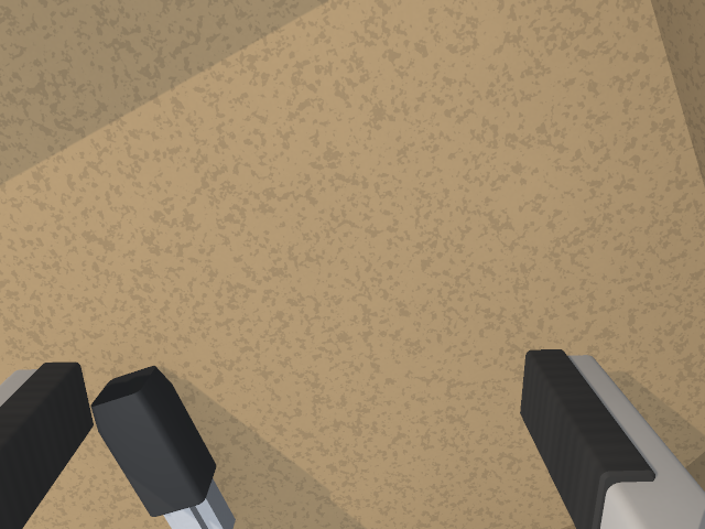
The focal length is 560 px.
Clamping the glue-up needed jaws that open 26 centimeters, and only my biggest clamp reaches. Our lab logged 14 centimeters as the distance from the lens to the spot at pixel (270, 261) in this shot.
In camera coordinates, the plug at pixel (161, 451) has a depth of 14.2 centimeters.
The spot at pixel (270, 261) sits 14 centimeters from the camera.
